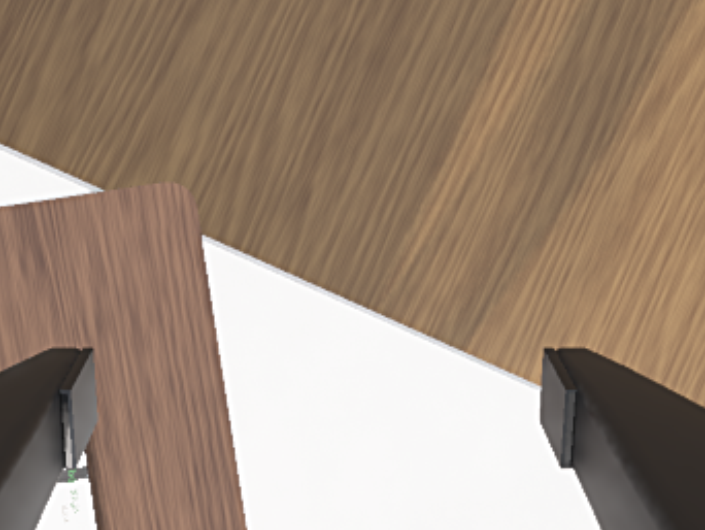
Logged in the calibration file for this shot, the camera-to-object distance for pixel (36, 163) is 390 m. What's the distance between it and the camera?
About 393 millimetres, going by the photo. Is 390 m a typo?
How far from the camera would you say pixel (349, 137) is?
It's about 1215 millimetres away.
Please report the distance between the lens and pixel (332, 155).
Roughly 1212 millimetres.
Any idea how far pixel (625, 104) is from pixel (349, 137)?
My estimate is 339 millimetres.
